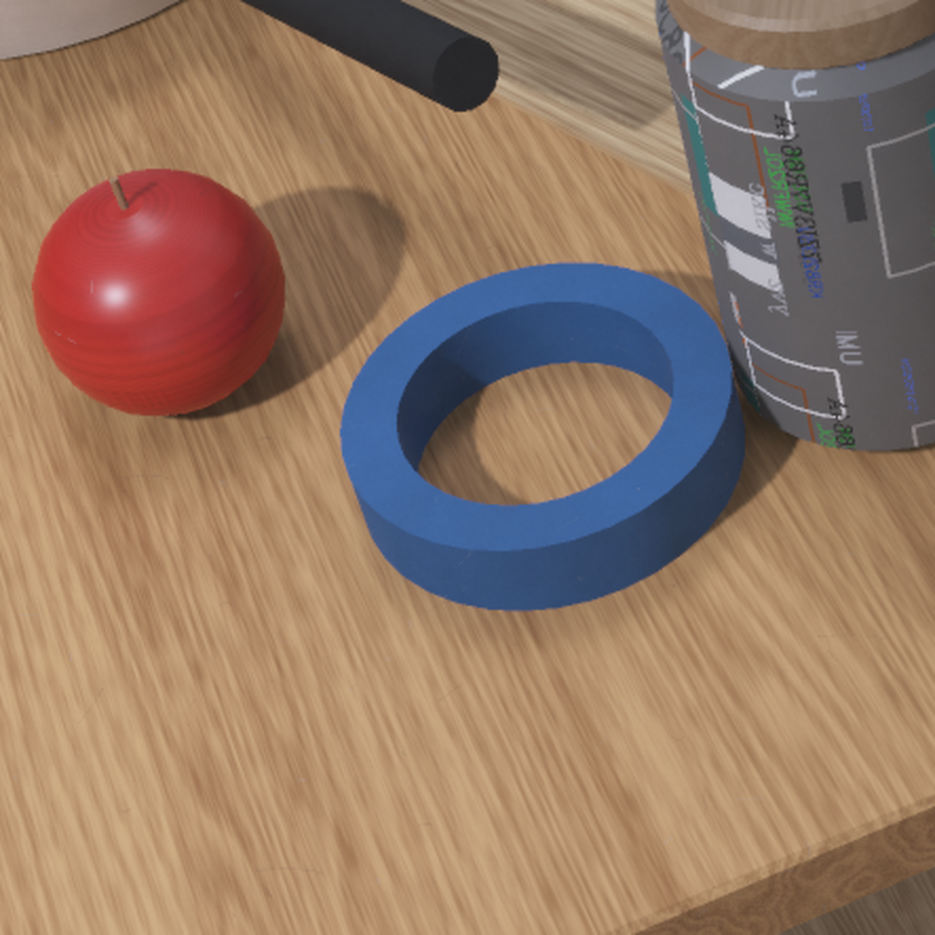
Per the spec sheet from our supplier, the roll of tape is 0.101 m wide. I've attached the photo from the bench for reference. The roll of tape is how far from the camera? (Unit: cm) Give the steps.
Physical size ~ 10.1 cm (your figure)
Opposite edges: (352, 479), (735, 394)
Apparent size = sqrt((735 - 352)**2 + (479 - 394)**2) = 392 px
Focal length ~ 2870 px
Distance = focal length * physical size / apparent size = 2870 * 10.1 / 392 = 73.9 cm
